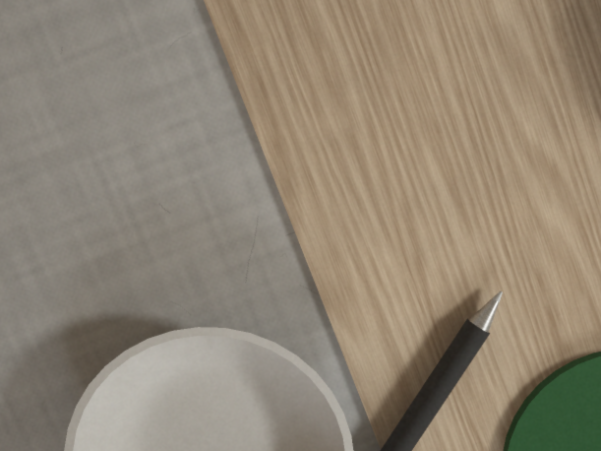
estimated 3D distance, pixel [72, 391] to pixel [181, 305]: 5.4 centimeters
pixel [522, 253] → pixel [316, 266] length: 7.6 centimeters
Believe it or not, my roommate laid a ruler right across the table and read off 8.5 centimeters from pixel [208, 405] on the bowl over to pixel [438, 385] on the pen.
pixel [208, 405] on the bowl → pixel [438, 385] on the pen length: 8.5 centimeters
